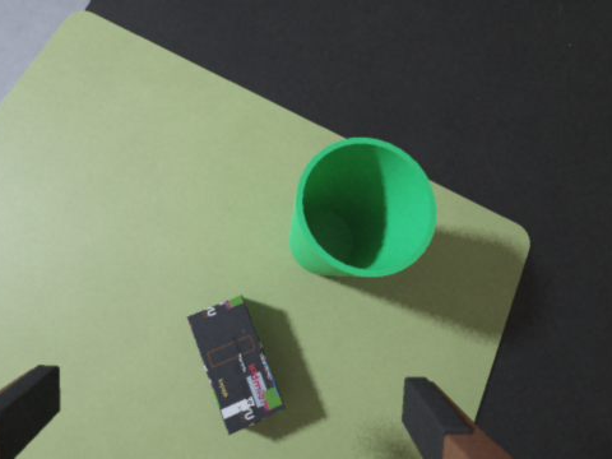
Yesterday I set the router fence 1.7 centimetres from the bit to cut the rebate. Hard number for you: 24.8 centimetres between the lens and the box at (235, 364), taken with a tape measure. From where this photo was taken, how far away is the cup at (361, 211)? 28.3 centimetres.
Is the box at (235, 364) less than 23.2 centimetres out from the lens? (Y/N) N.
